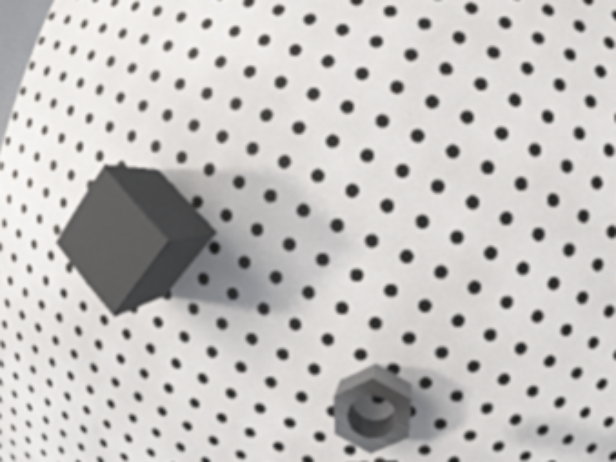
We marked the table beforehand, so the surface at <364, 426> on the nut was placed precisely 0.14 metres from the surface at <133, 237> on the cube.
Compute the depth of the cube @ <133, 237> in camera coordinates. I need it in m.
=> 0.177
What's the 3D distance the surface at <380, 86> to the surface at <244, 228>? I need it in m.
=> 0.095
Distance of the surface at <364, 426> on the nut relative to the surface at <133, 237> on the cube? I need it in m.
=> 0.14
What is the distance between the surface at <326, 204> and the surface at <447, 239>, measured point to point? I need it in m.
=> 0.059
